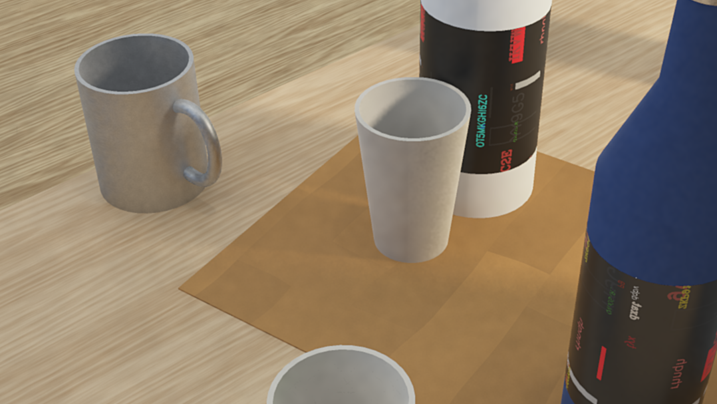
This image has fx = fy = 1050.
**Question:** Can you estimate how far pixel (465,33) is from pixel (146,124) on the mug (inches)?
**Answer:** About 9.1in.

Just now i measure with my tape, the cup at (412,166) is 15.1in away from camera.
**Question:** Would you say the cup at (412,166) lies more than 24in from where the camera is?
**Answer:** No.

